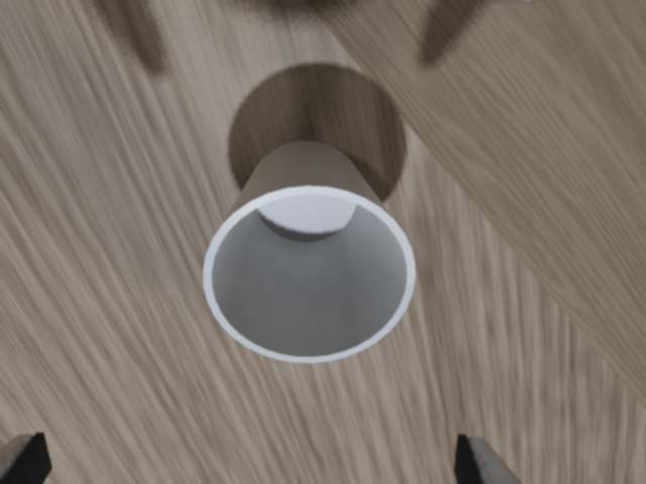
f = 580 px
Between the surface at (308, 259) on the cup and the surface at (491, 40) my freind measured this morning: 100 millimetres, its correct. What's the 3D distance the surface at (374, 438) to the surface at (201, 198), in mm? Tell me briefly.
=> 153 millimetres
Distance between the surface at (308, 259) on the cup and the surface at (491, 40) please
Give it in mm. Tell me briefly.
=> 100 millimetres
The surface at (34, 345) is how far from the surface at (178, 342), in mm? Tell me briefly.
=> It comes to 61 millimetres.
